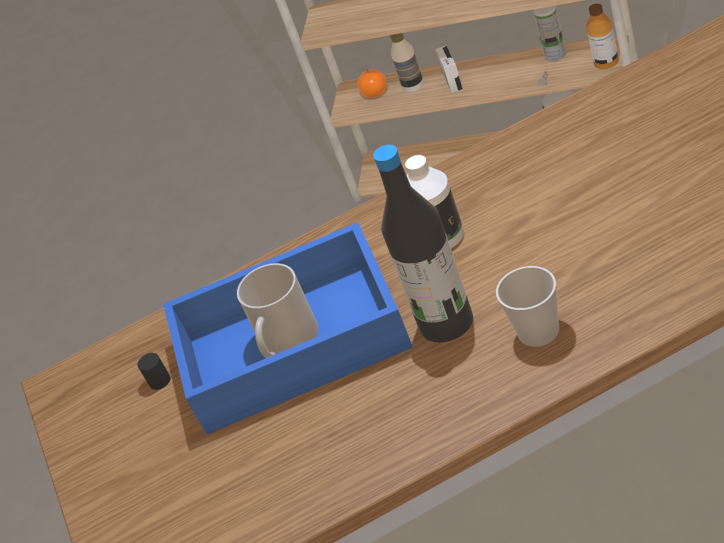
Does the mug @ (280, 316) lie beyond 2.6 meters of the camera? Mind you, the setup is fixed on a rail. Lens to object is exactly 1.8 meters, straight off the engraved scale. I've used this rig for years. no
